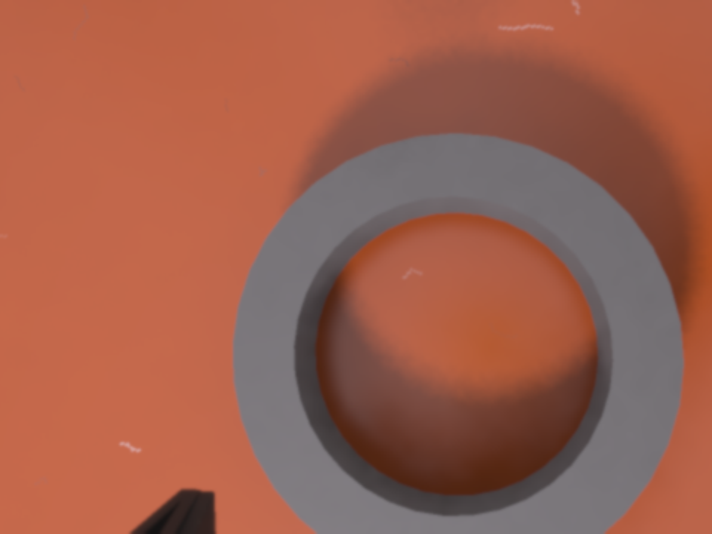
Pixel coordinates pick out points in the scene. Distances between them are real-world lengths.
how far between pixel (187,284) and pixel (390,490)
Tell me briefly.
I get 8.1 centimeters.
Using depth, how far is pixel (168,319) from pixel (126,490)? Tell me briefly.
Looks like 4.9 centimeters.
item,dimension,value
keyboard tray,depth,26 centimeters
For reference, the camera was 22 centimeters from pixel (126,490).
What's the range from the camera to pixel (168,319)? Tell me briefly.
The camera is 22.3 centimeters from pixel (168,319).
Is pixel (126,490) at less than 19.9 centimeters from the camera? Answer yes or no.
no
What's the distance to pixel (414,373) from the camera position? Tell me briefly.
21 centimeters.
